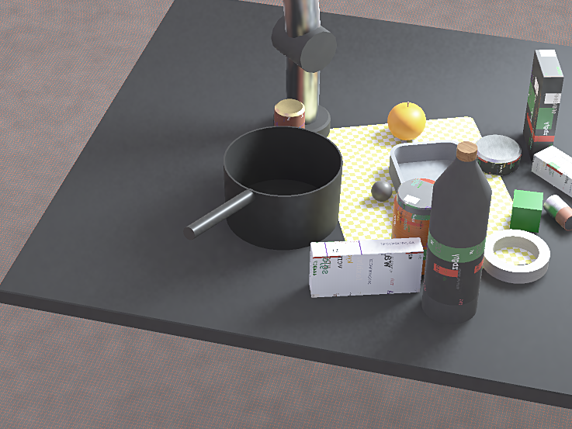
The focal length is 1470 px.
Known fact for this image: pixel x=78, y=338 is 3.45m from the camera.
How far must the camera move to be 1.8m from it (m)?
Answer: 1.65m.
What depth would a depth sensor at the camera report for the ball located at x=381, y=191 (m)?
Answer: About 2.5m.
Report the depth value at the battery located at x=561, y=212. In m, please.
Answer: About 2.46m.
